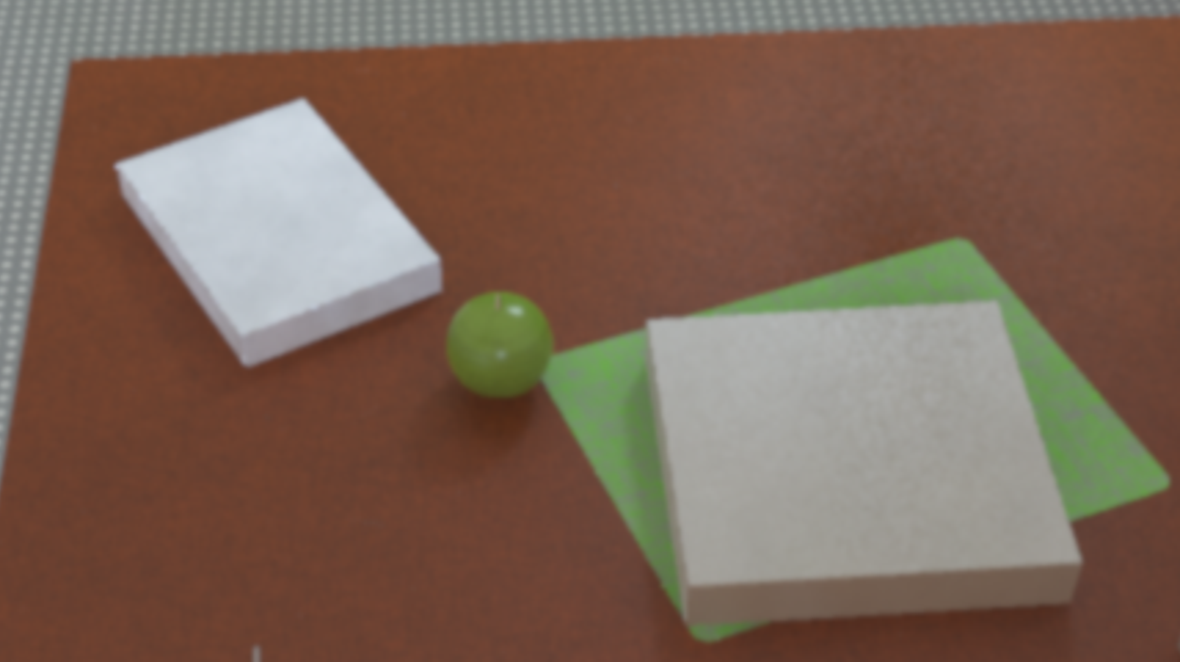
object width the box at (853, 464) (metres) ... 0.226
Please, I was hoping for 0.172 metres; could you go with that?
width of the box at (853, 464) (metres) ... 0.226
